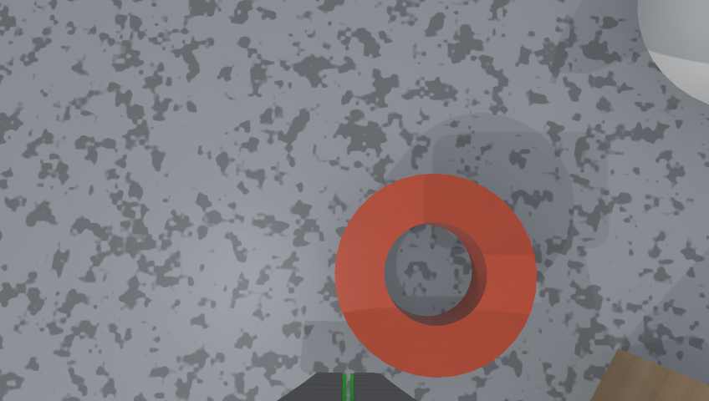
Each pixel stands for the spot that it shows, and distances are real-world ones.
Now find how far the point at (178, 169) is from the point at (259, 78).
~4.4 cm
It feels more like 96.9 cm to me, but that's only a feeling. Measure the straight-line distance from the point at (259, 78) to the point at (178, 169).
~4.4 cm
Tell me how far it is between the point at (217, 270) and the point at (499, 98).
~11.9 cm
